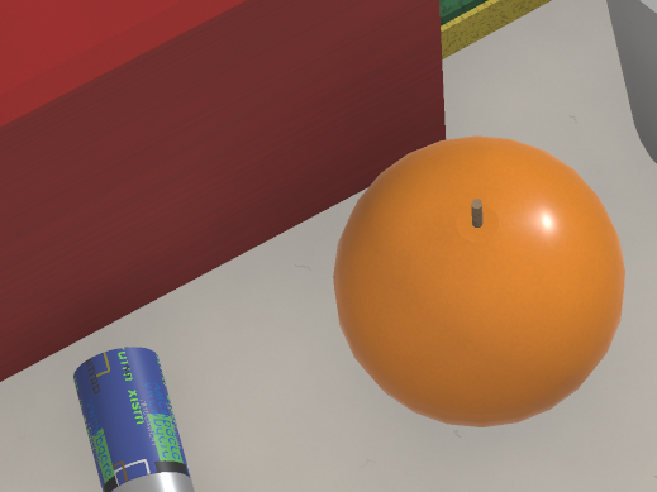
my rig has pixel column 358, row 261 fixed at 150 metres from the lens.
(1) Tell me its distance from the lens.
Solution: Roughly 0.97 metres. The 150 metres figure must have the wrong number or unit.
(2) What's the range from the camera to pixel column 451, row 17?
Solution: Its depth is about 1.031 metres.
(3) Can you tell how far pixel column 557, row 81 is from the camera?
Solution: Close to 1.046 metres.
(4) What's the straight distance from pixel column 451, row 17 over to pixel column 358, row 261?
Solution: They're about 0.089 metres apart.
